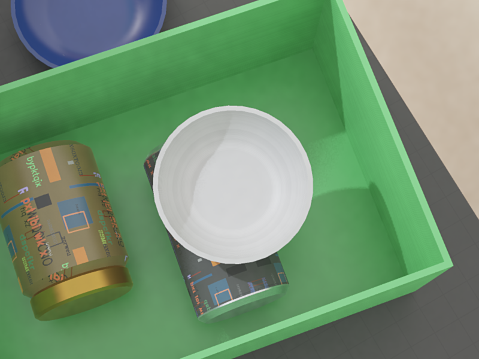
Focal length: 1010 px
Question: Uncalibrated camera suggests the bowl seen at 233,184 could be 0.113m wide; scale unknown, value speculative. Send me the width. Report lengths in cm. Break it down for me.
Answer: Depth ≈ 64.0 cm
Endpoints: (153, 184), (312, 184)
Size in pixels = 312 - 153 = 159 px
Physical size = depth * size in pixels / focal length = 64.0 * 159 / 1010 = 10.1 cm
